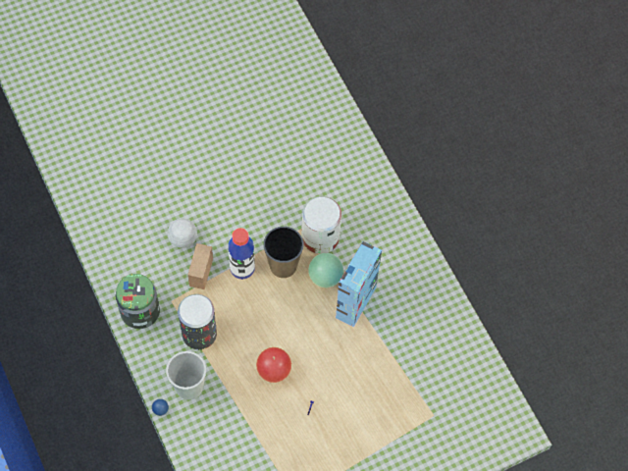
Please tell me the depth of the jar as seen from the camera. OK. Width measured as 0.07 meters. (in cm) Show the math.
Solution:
Physical size = 7.0 cm, as given
Edges: (118, 306), (157, 296)
Size in pixels = √((157 - 118)² + (306 - 296)²) = 40 px
Focal length ≈ 1360 px
Distance from the camera = focal length × physical size / size in pixels = 1360 × 7.0 / 40 = 238.0 cm
